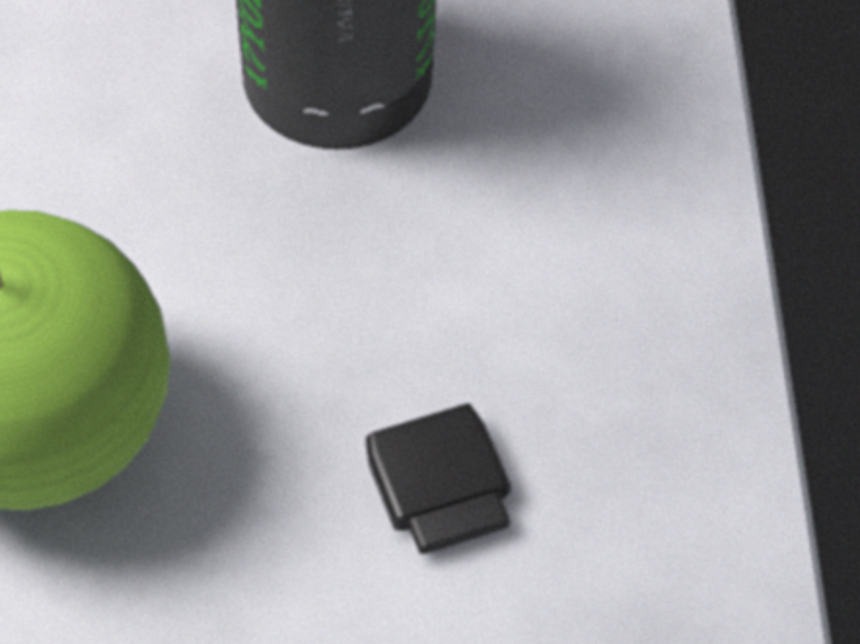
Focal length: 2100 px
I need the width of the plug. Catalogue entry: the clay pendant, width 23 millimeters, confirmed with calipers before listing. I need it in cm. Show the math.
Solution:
Depth ≈ 49.7 cm
Opposite edges: (383, 498), (501, 459)
Size in pixels = √((501 − 383)² + (498 − 459)²) = 124 px
True size = depth × size in pixels ÷ focal length = 49.7 × 124 ÷ 2100 = 2.9 cm
